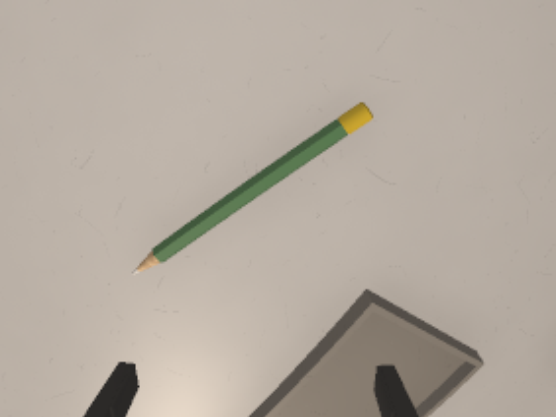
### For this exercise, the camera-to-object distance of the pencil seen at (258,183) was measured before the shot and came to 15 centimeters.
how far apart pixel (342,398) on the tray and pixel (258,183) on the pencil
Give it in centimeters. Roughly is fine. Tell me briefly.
I get 12 centimeters.

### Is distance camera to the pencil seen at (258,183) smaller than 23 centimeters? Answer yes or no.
yes

